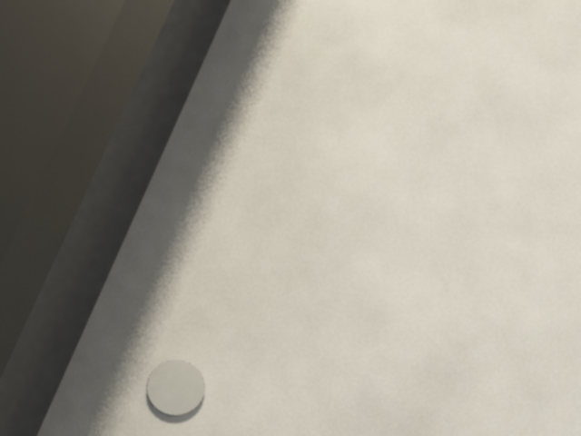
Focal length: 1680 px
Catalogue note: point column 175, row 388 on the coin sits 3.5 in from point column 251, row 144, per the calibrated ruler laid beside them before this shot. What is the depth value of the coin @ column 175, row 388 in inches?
20.9
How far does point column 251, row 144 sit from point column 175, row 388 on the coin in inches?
3.5
